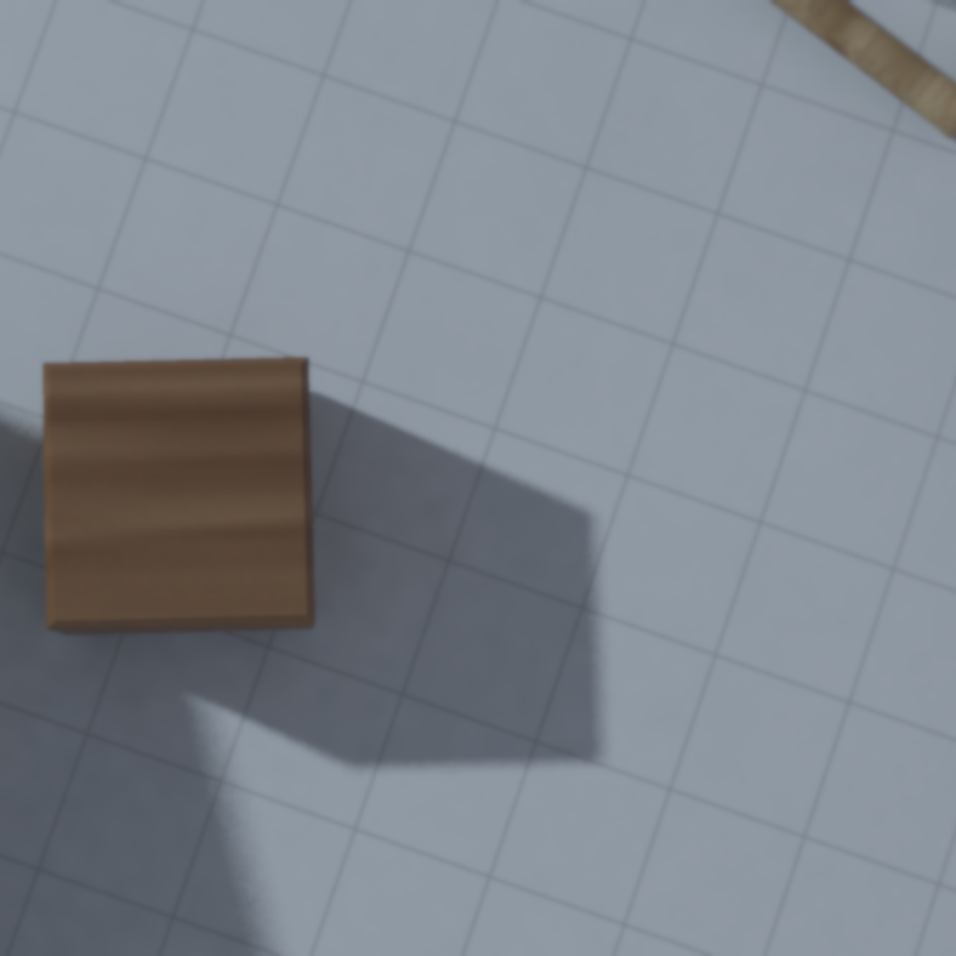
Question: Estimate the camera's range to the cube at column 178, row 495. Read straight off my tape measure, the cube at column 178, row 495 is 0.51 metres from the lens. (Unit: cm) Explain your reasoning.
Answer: Distance from the camera ≈ 51.0 cm (from the question)
Answer: 51.0 cm
